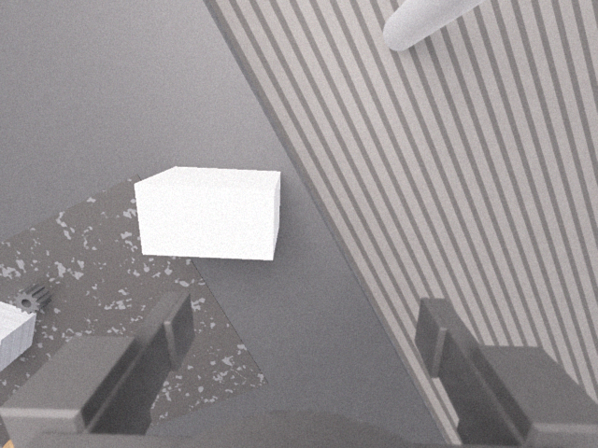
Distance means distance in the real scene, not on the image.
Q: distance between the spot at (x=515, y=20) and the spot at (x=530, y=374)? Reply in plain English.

It's about 108.5 cm.

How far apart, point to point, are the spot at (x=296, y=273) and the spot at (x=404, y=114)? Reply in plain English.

Straight line: 76.4 cm.

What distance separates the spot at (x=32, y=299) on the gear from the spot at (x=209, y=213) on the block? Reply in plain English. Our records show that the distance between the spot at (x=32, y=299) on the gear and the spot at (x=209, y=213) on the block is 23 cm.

23 cm

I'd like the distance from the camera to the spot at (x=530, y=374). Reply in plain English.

The camera is 7.7 cm from the spot at (x=530, y=374).

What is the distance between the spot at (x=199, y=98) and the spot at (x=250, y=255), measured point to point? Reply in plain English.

It comes to 14.1 cm.

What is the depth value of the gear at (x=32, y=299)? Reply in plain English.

Depth: 31.1 cm.

